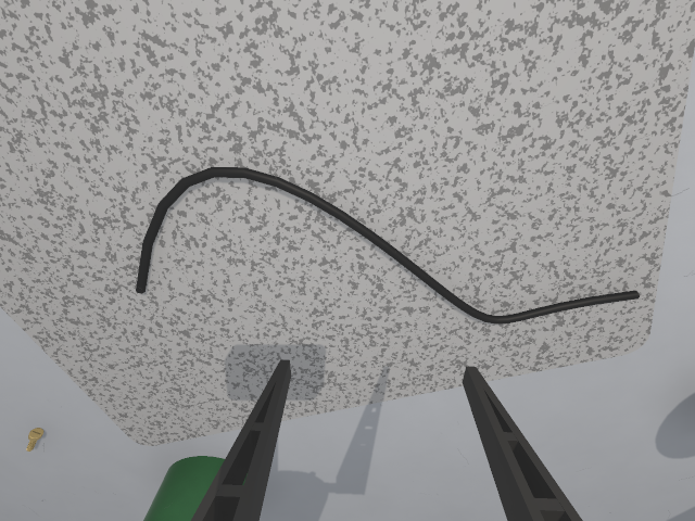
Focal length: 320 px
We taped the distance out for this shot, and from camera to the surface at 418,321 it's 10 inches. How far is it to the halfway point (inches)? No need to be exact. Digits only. 5
